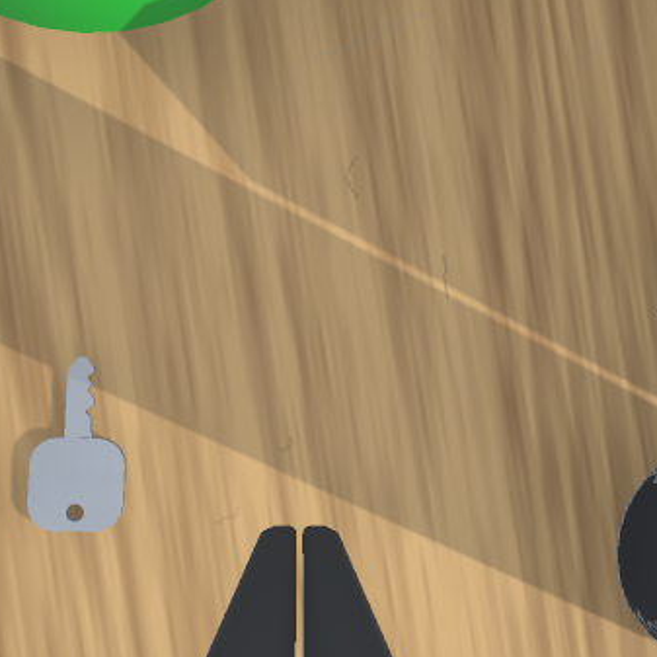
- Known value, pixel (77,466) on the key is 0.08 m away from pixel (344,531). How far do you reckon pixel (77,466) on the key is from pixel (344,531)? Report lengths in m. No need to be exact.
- 0.08 m.
